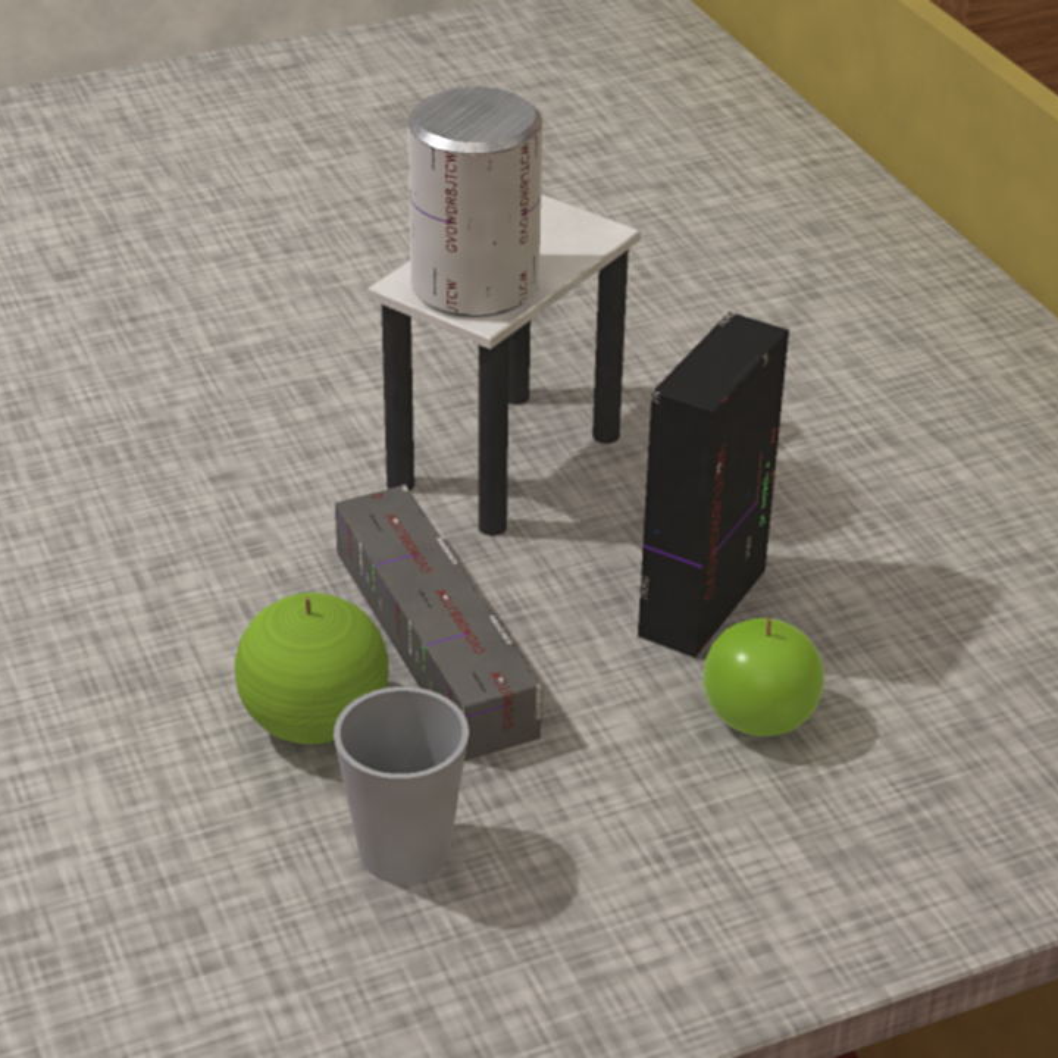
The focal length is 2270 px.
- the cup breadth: 2.3 inches
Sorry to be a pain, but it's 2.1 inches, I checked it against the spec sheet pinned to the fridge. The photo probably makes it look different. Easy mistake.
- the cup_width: 2.1 inches
